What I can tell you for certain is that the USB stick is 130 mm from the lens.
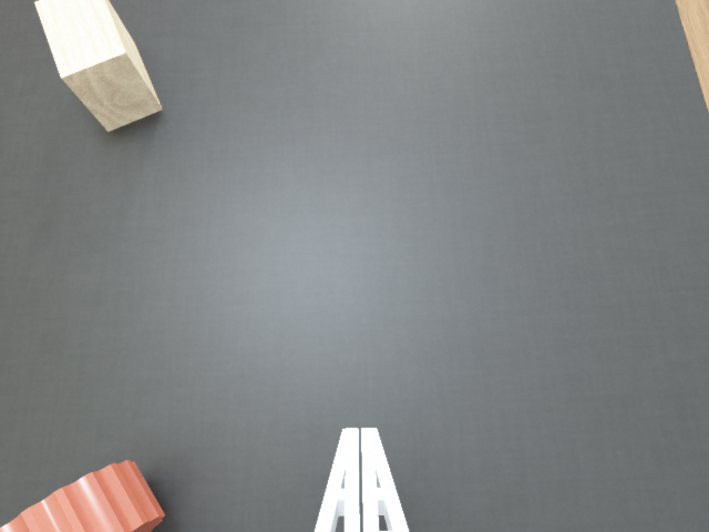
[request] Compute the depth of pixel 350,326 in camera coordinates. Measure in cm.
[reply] Depth: 19.6 cm.
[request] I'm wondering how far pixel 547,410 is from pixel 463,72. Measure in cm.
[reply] roughly 14.7 cm
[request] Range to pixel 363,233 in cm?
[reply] It's 20.8 cm away.
